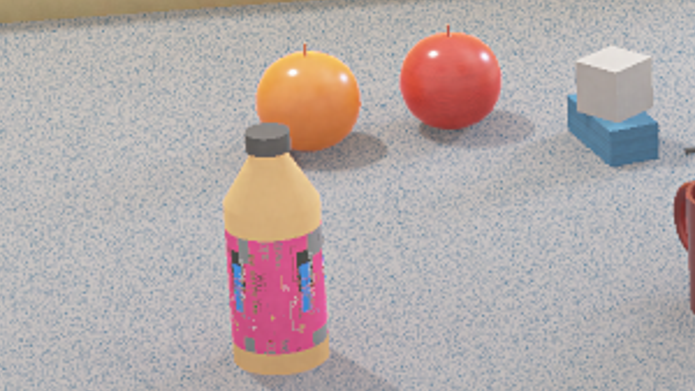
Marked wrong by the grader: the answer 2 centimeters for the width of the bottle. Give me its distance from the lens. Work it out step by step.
Real span: about 6.3 cm
Edges: (228, 251), (323, 245)
Apparent span = sqrt((323 - 228)^2 + (251 - 245)^2) = 95 px
Focal length: about 4760 px
Distance = focal length * real span / apparent span = 4760 * 6.3 / 95 = 315.7 cm
